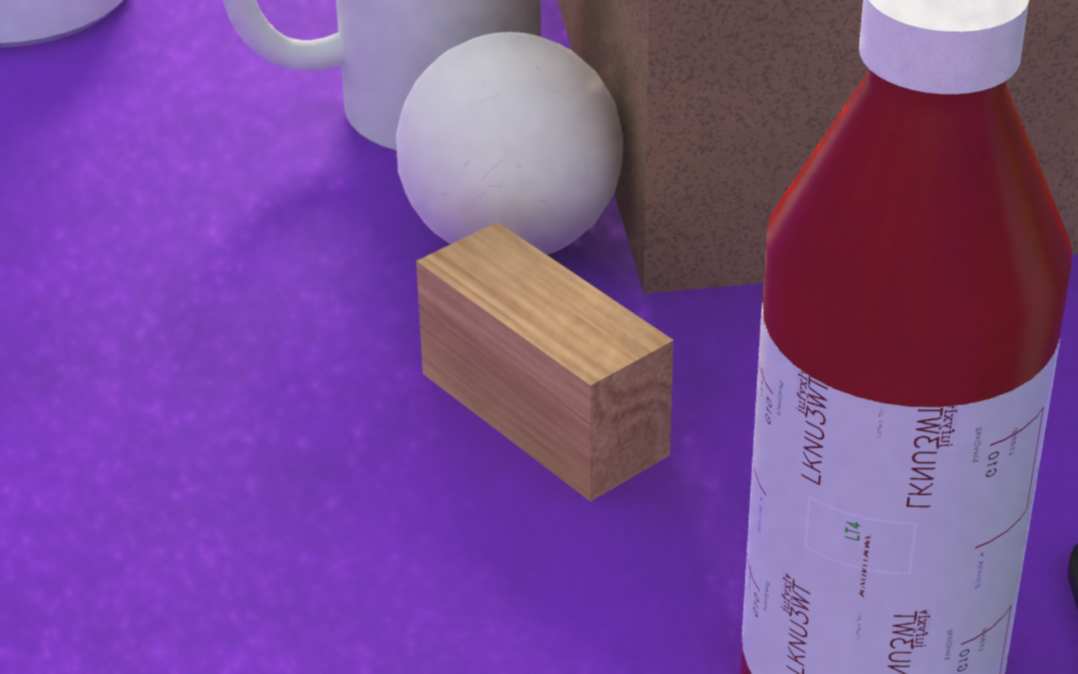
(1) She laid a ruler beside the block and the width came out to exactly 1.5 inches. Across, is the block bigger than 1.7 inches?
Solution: no
